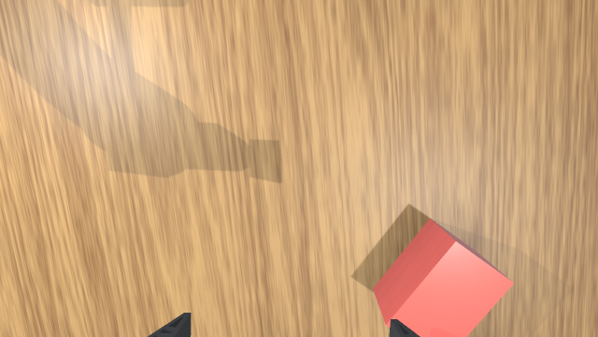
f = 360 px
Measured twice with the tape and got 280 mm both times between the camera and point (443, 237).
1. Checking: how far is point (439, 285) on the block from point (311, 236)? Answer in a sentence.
The Euclidean distance from point (439, 285) on the block to point (311, 236) measures 112 mm.
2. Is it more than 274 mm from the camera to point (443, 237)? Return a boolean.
True
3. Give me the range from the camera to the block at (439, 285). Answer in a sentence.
Seen from the camera, the block at (439, 285) lies at a depth of 268 mm.
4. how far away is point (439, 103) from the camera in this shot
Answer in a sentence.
The distance between the lens and point (439, 103) is 301 mm.
